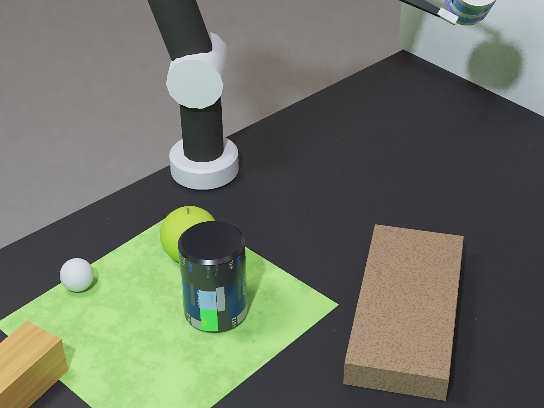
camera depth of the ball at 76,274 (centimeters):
110
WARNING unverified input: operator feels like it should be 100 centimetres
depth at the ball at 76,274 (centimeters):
110
